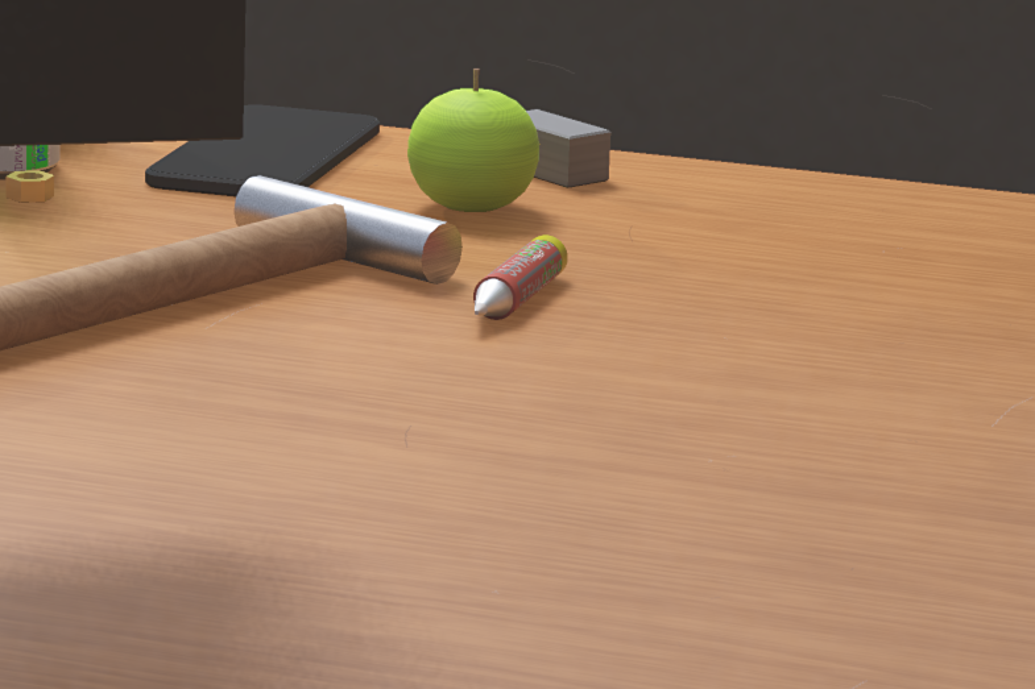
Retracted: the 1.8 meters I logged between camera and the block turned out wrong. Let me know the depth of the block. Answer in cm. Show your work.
Actual size ≈ 3.3 cm
Opposite edges: (539, 148), (609, 148)
Size in the image = 609 - 539 = 70 px
Focal length ≈ 3750 px
Distance from the camera = focal length * actual size / size in the image = 3750 * 3.3 / 70 = 176.8 cm
